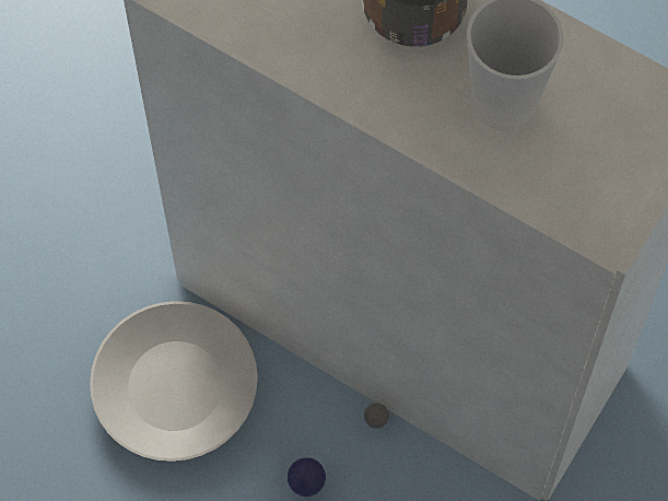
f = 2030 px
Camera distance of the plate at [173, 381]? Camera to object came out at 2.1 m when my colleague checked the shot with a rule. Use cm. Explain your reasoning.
Distance ≈ 210.0 cm (given)
No estimate is needed, so the answer is 210.0 cm.
